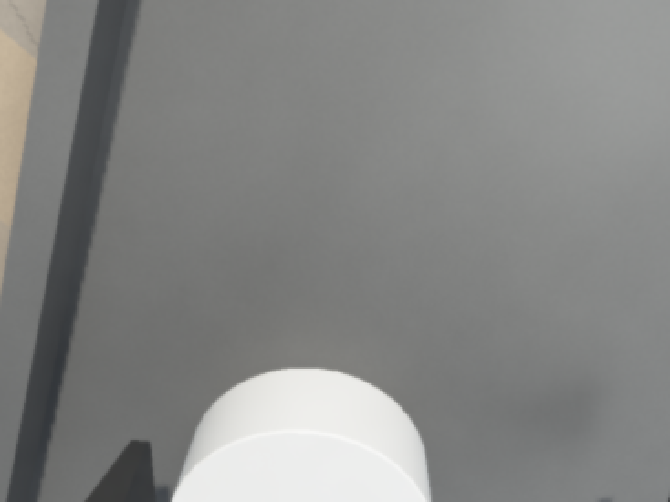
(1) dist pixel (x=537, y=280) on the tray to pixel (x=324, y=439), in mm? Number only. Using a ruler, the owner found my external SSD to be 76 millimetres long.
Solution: 51
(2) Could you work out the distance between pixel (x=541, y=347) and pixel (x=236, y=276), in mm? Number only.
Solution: 62
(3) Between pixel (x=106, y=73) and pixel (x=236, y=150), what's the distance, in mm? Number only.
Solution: 25
